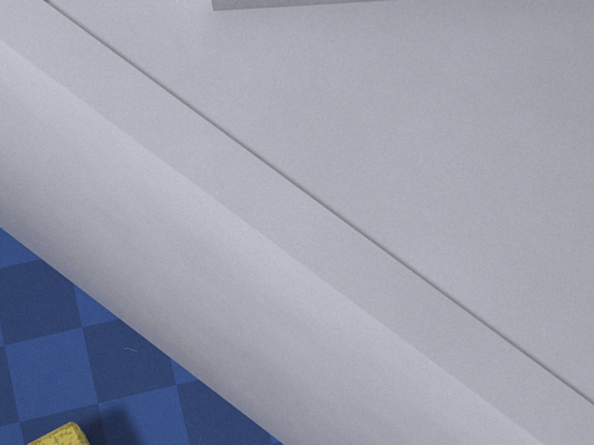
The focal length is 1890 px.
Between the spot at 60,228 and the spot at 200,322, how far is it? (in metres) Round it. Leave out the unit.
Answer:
0.07
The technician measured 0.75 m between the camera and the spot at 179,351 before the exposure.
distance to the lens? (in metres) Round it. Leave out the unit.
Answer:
0.75
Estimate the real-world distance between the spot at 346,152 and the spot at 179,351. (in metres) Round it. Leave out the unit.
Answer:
0.31
